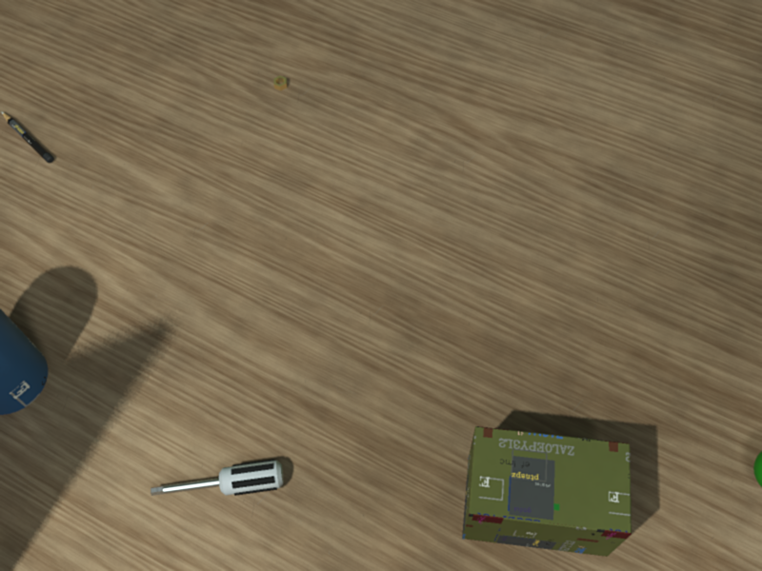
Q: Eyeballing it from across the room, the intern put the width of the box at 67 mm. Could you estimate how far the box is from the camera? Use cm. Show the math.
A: Actual size ≈ 11.0 cm
Edge pixels: (467, 482), (630, 501)
Apparent size = sqrt((630 - 467)^2 + (501 - 482)^2) = 164 px
Focal length ≈ 830 px
Distance = focal length * actual size / apparent size = 830 * 11.0 / 164 = 55.7 cm
